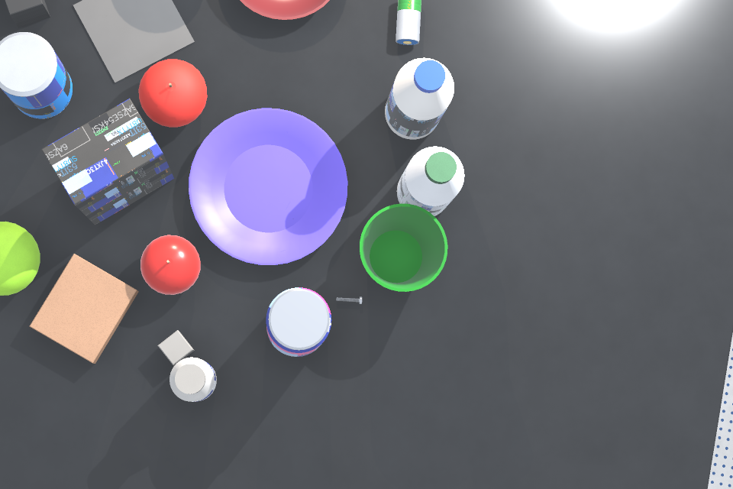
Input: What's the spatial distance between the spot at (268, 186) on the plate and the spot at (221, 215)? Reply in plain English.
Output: The vector from the spot at (268, 186) on the plate to the spot at (221, 215) has a length of 6 cm.
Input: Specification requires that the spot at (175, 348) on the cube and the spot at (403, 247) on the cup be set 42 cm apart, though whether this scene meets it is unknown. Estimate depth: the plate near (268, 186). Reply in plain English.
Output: Seen from the camera, the plate near (268, 186) lies at a depth of 155 cm.
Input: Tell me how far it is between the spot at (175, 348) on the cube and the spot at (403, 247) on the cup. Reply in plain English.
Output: Going straight from the spot at (175, 348) on the cube to the spot at (403, 247) on the cup covers 27 cm.
